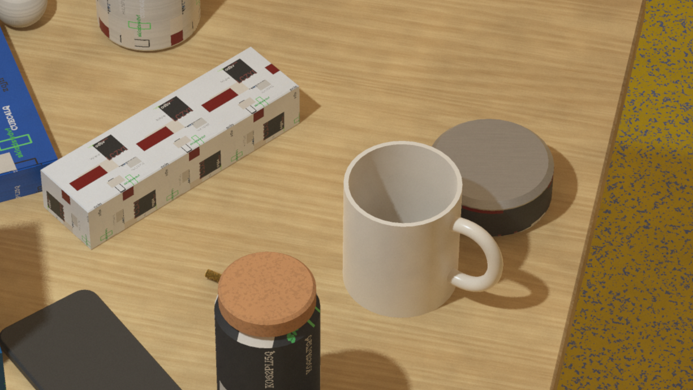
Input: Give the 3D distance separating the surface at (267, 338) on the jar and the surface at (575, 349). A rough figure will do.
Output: About 1 m
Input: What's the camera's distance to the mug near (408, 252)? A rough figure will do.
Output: About 1.9 m
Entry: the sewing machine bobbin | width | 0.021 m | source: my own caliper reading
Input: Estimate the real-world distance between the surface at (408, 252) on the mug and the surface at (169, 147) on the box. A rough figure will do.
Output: About 0.2 m
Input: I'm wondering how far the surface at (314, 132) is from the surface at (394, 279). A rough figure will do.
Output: About 0.2 m
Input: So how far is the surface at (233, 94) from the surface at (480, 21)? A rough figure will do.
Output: About 0.2 m
